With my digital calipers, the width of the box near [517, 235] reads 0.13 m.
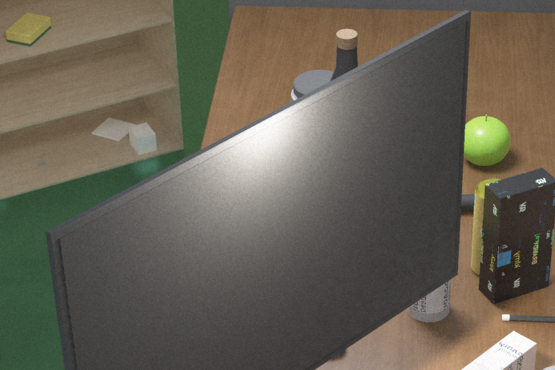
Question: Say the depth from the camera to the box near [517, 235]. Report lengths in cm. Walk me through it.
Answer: Physical size: about 13.0 cm (given)
Edge pixels: (482, 234), (552, 238)
Size in the image = sqrt((552 - 482)^2 + (238 - 234)^2) = 70 px
Focal length: about 1630 px
Distance = focal length * physical size / size in the image = 1630 * 13.0 / 70 = 302.7 cm
